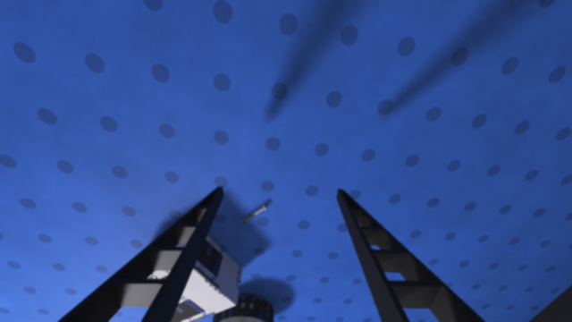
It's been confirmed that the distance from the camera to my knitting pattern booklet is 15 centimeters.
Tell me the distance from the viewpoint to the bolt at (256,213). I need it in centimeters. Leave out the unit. 21.2
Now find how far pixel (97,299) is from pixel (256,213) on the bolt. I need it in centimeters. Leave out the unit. 14
